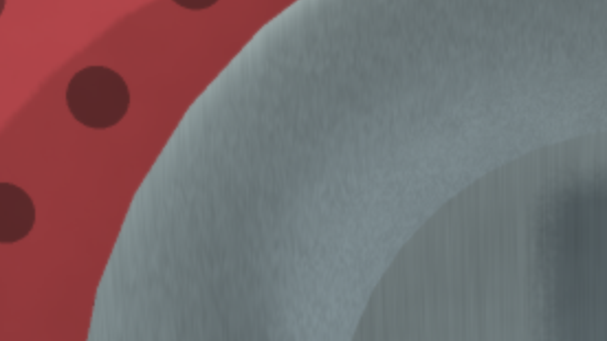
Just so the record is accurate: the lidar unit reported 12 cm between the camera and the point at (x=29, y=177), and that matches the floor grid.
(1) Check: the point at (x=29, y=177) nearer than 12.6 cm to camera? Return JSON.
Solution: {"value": true}
